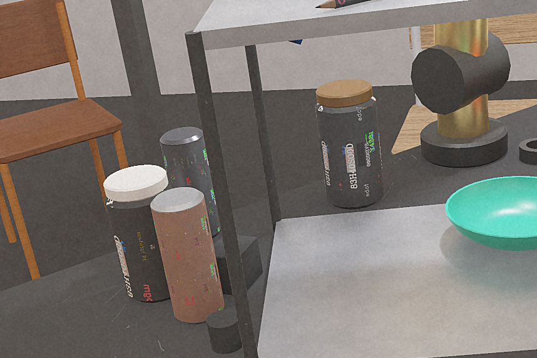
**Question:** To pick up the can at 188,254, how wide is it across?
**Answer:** 51 millimetres.

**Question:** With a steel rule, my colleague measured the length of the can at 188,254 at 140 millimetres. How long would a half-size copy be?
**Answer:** 70 millimetres.

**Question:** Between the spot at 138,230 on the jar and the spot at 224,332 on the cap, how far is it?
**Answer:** 153 millimetres.

